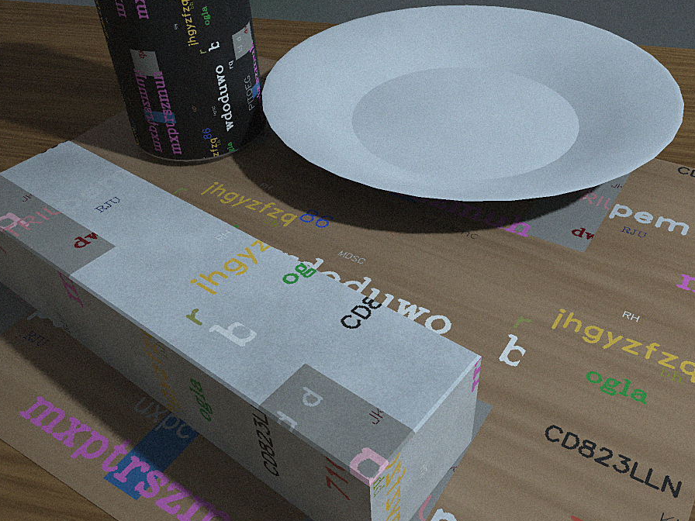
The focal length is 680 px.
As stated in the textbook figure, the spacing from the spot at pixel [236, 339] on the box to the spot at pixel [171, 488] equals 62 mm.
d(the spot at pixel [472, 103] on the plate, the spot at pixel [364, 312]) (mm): 245
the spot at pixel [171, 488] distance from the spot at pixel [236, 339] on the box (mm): 62
